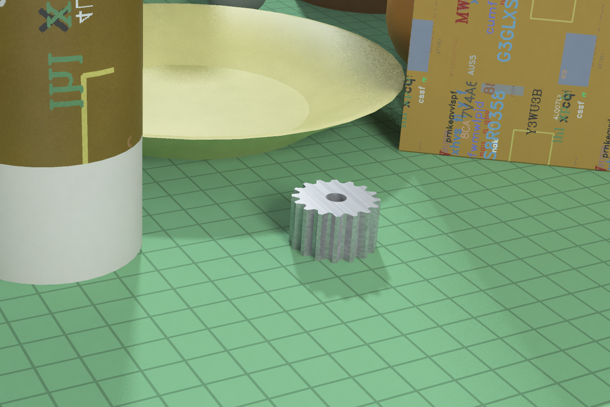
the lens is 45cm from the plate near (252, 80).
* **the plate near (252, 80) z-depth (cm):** 45
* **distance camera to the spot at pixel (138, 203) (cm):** 31
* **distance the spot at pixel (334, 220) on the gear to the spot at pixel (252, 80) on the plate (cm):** 15
